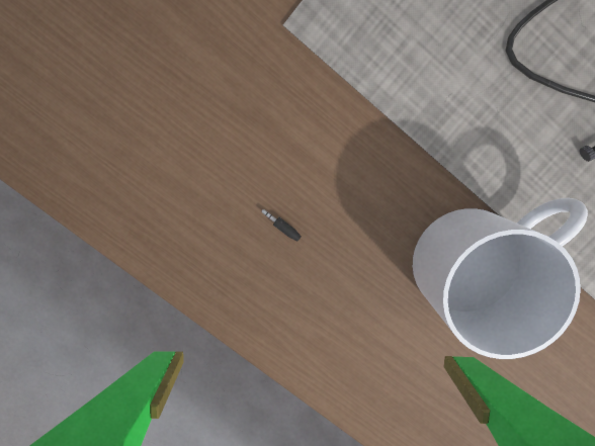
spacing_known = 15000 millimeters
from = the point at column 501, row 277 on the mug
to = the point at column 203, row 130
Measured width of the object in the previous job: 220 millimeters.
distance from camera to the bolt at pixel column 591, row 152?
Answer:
344 millimeters.
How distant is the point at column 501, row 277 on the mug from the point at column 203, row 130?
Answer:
About 267 millimeters, going by the photo. Is 15000 millimeters a typo?
